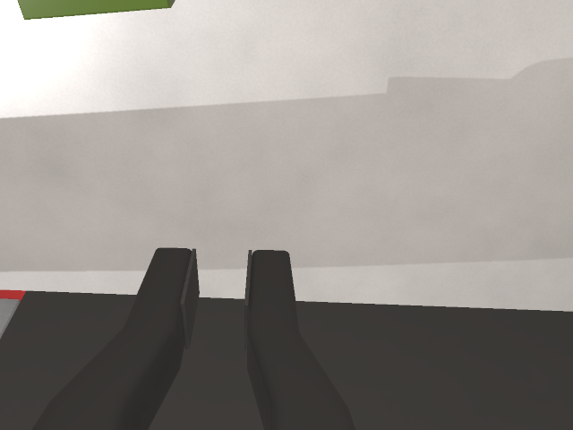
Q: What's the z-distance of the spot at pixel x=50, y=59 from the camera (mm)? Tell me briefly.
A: It's roughly 189 mm from the lens.
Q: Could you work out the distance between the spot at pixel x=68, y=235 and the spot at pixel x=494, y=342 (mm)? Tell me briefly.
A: 591 mm or so.
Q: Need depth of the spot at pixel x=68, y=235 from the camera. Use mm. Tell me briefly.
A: Depth: 240 mm.
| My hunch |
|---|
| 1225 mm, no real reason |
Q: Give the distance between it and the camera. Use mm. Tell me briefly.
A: Approximately 240 mm.
